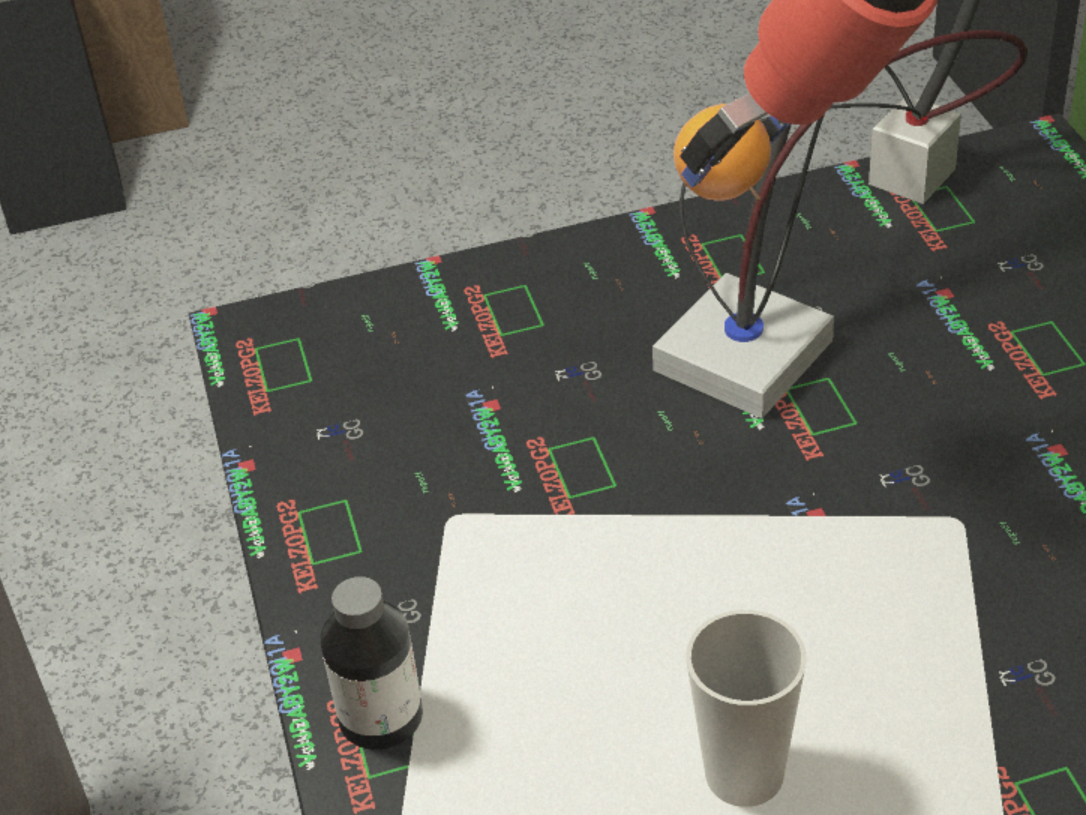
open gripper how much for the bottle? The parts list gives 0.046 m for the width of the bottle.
0.046 m
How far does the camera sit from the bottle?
0.975 m
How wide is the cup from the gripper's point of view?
0.053 m
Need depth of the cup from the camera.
0.927 m
